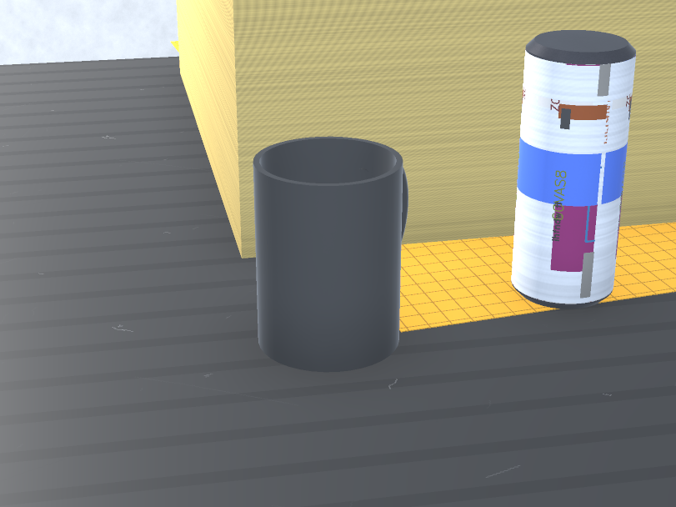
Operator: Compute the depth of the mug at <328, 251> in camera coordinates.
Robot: It's roughly 21.7 in from the lens.
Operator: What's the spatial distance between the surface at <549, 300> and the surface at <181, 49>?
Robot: Looks like 19.4 in.
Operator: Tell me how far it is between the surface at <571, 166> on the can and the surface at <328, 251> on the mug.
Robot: approx 5.3 in
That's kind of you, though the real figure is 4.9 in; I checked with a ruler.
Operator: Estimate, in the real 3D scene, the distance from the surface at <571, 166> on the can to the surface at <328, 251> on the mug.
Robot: Straight line: 4.9 in.
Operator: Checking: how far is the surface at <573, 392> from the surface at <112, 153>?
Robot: It comes to 15.4 in.
